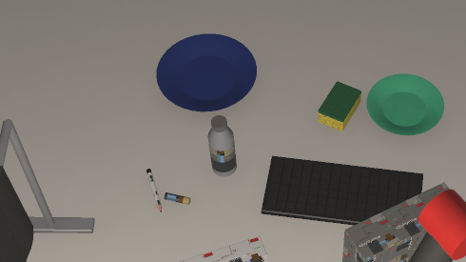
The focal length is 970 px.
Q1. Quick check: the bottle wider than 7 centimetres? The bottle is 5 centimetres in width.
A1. No

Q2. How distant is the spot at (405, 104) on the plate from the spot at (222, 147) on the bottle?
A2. 45 centimetres

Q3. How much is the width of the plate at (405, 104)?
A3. 17 centimetres

